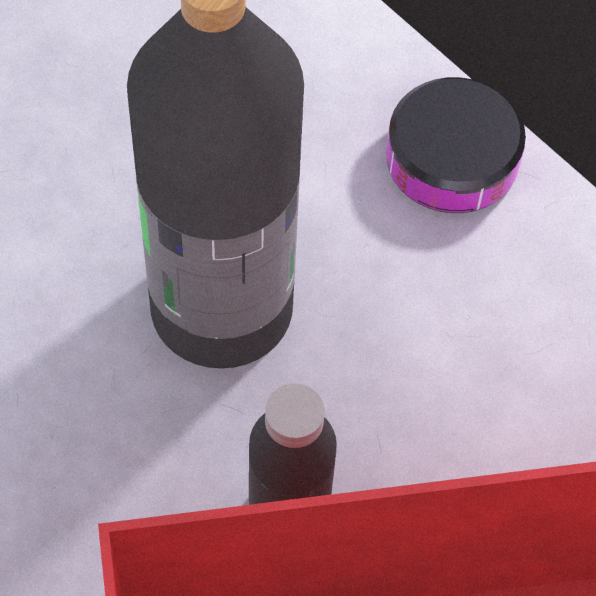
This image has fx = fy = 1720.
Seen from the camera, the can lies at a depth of 106.5 cm.
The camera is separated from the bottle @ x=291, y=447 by 87.6 cm.
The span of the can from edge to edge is 8.4 cm.
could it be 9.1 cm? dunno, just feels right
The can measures 8.4 cm across.
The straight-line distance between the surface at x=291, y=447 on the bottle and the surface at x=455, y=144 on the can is 27.9 cm.
